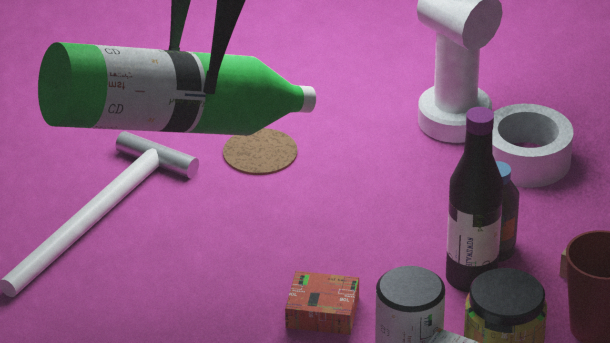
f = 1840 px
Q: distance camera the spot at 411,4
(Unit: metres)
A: The camera is 2.6 m from the spot at 411,4.
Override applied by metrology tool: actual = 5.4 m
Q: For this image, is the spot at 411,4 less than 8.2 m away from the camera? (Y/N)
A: Y
